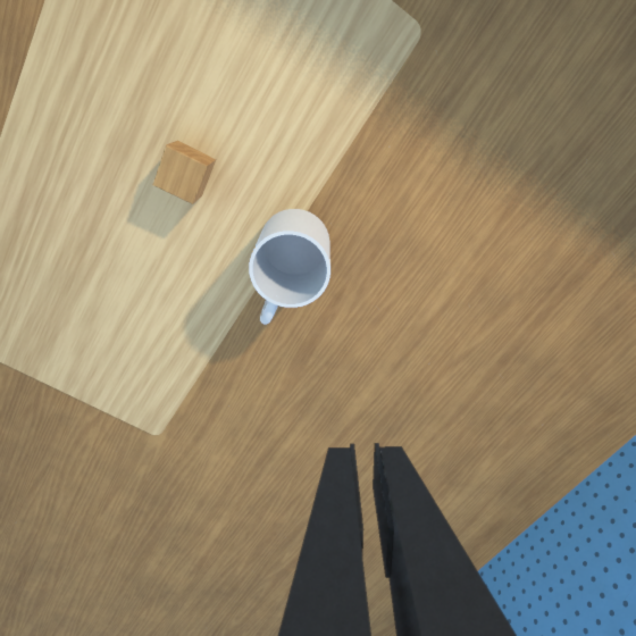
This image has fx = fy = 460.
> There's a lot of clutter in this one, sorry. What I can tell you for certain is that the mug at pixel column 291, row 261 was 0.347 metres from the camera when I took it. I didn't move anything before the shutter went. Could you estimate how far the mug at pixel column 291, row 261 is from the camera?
0.347 metres.
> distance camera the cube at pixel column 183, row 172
0.295 metres.
